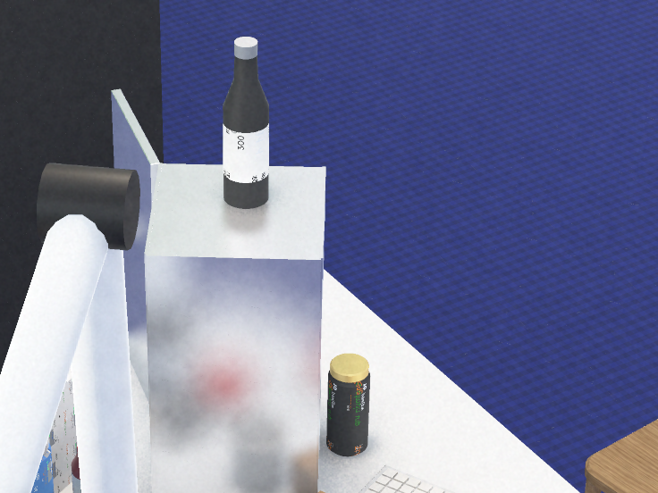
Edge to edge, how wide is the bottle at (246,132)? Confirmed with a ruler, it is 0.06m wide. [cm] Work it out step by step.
True size = 6.0 cm, as given
There's nothing to calculate: the width is 6.0 cm.
